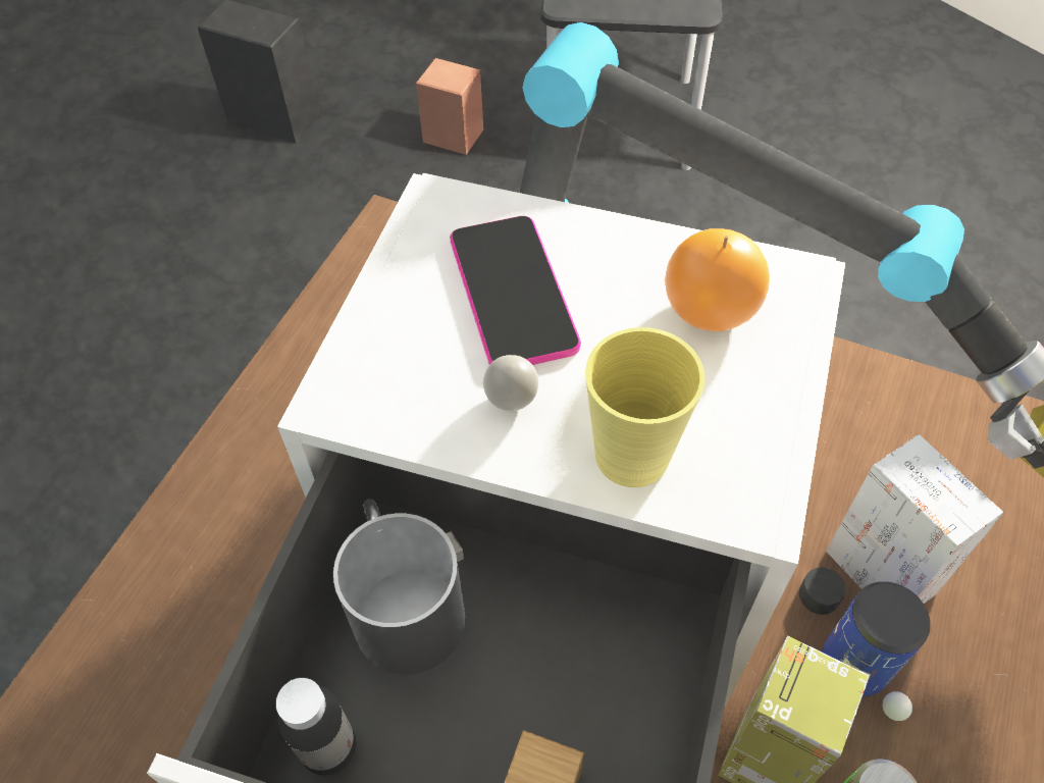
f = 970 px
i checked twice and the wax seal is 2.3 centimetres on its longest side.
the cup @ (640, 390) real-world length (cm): 10.6
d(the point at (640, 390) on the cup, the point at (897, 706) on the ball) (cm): 45.5
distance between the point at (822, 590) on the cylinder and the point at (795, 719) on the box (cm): 25.6
